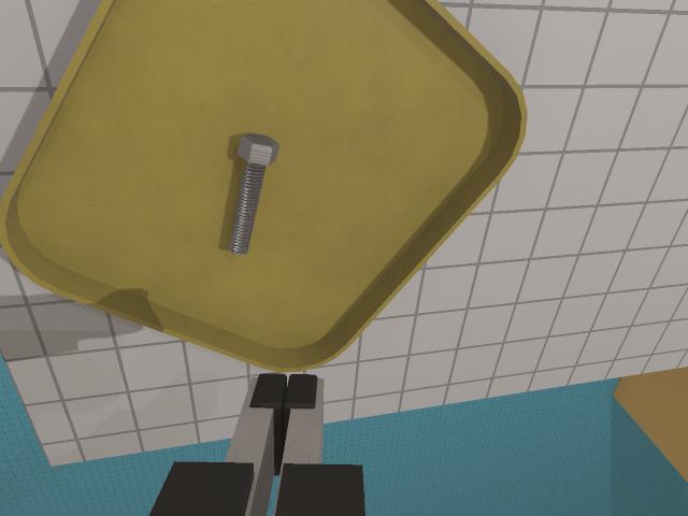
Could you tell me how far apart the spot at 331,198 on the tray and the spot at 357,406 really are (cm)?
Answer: ~17.4 cm
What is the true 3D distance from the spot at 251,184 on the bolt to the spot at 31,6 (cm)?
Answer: ~10.6 cm
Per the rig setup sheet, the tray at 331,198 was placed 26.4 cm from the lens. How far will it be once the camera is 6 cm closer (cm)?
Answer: 20.4 cm
